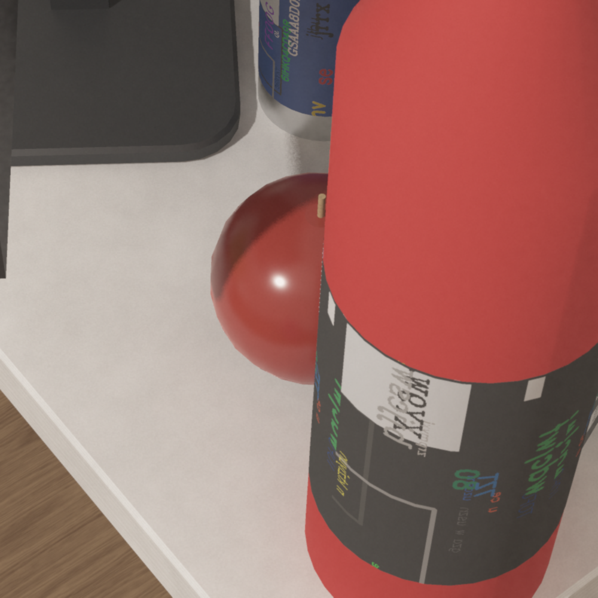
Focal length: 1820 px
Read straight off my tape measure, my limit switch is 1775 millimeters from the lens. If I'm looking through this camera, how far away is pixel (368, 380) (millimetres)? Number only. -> 518
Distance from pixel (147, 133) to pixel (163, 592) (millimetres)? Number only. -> 677
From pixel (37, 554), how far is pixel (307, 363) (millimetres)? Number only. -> 774
